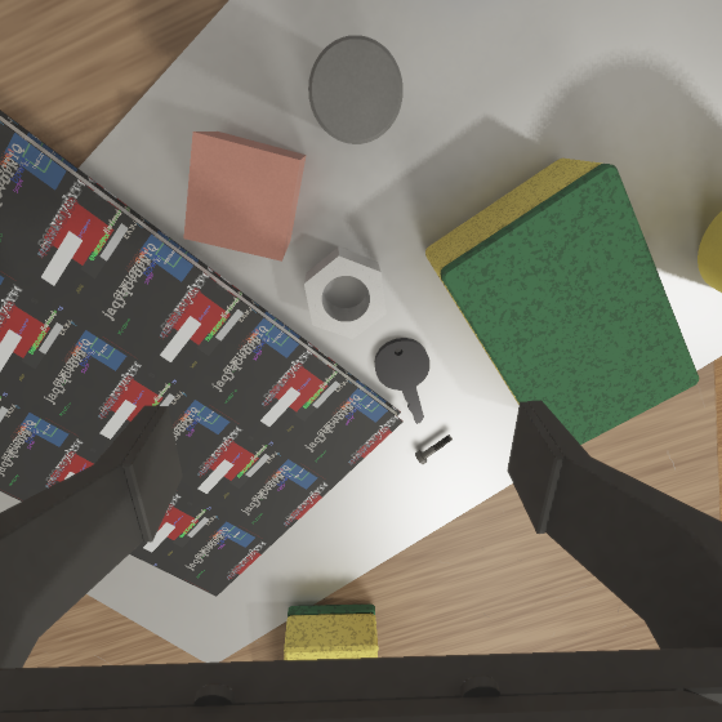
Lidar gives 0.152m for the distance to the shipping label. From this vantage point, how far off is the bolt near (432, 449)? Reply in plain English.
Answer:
Around 0.248m.
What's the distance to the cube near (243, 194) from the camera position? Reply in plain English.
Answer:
It's 0.159m away.
